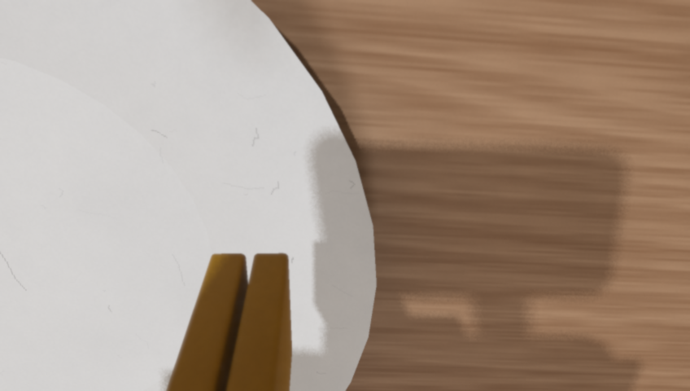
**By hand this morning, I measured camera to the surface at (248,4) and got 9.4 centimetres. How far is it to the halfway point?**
4.7 centimetres

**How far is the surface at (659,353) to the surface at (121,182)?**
16.9 centimetres

